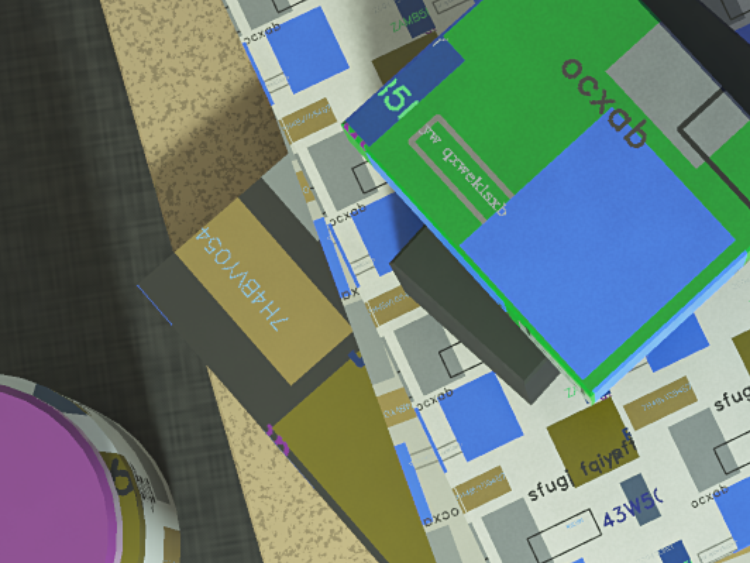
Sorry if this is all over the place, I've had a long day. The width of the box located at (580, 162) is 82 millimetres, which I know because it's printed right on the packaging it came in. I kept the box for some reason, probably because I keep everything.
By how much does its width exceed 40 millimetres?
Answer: 42 millimetres
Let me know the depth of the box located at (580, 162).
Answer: 749 millimetres
